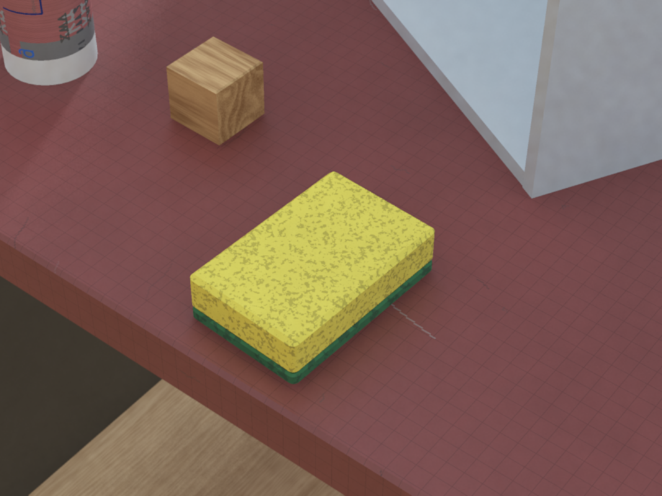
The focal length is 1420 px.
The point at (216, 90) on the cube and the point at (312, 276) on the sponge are 4.8 inches apart.
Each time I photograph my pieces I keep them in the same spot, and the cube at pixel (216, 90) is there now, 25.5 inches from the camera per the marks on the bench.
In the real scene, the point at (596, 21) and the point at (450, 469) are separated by 7.7 inches, point to point.
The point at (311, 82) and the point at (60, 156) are 5.1 inches apart.
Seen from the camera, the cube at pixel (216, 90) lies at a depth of 25.5 inches.
